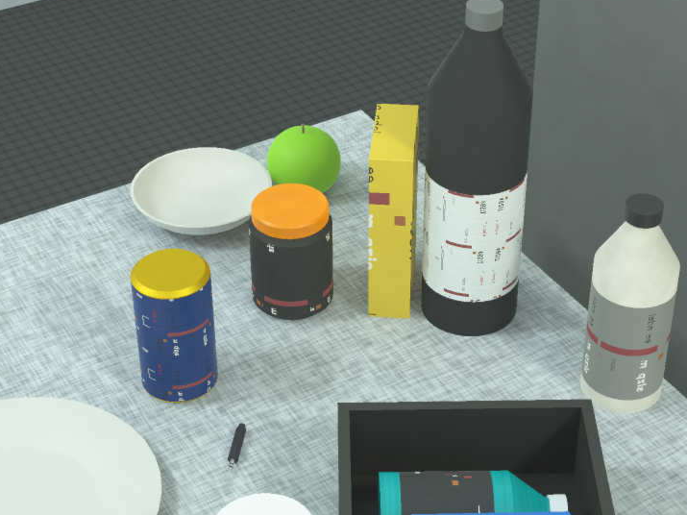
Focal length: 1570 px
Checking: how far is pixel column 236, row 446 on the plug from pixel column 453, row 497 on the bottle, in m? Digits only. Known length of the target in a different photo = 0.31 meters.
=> 0.214
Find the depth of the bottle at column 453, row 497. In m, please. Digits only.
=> 1.164
